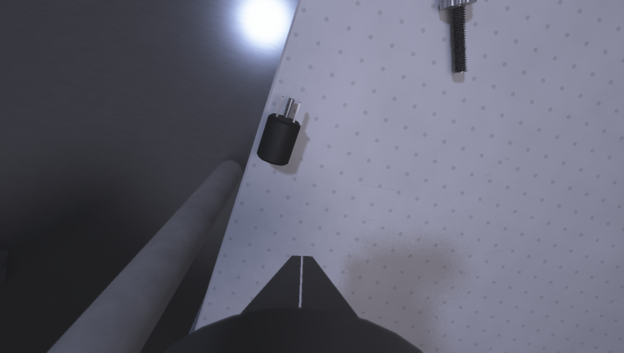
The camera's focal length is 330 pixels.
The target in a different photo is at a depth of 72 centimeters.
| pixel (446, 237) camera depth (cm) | 30 |
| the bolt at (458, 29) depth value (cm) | 23 |
